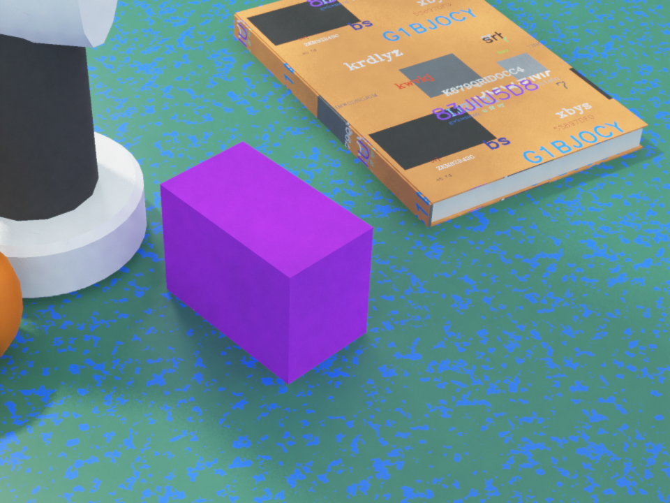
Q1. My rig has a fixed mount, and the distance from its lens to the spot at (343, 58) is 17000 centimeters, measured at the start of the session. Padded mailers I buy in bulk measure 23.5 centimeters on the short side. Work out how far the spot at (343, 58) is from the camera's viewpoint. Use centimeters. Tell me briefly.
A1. I think there's been a mix-up: it looks like 83.5 centimeters, not 17000 centimeters.

